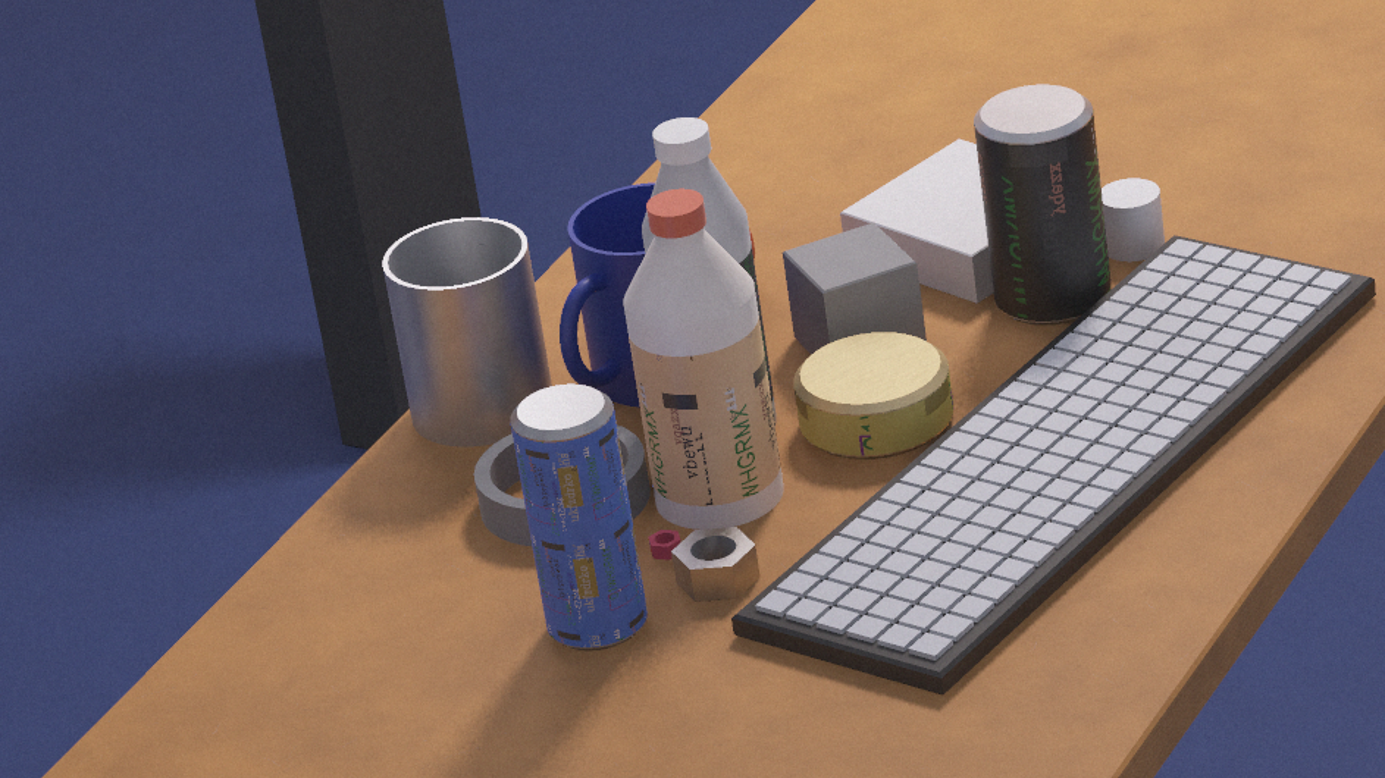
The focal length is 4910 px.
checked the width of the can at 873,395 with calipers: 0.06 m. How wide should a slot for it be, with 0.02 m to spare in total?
It works out to 0.08 m.
